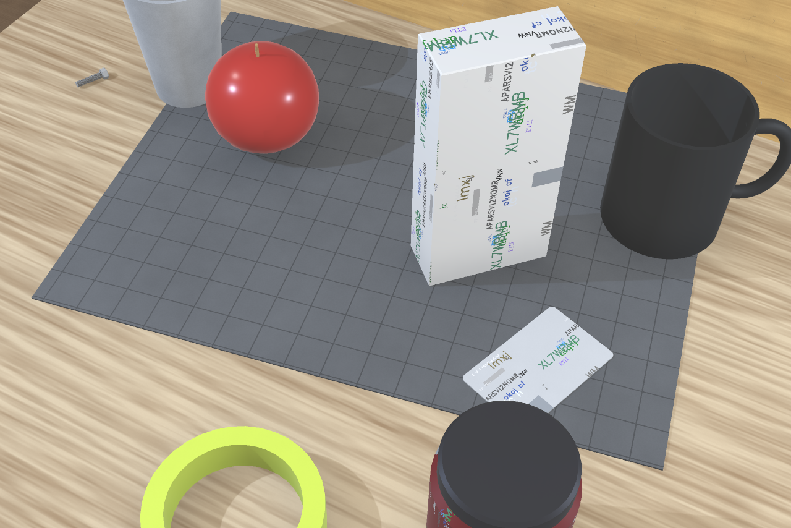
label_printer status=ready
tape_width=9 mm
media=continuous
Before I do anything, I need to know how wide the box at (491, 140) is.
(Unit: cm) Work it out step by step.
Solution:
Depth ≈ 62.4 cm
Opposite edges: (414, 143), (566, 148)
Size in the image = √((566 − 414)² + (148 − 143)²) = 152 px
Focal length ≈ 1020 px
True size = depth × size in the image / focal length = 62.4 × 152 / 1020 = 9.3 cm
